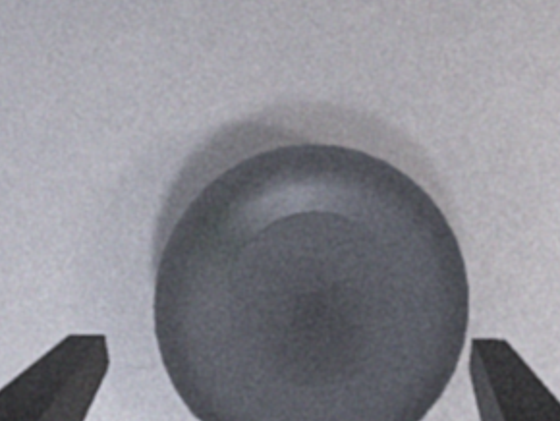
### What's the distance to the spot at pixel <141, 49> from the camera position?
0.437m.

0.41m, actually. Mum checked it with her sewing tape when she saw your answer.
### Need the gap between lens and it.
Depth: 0.41m.

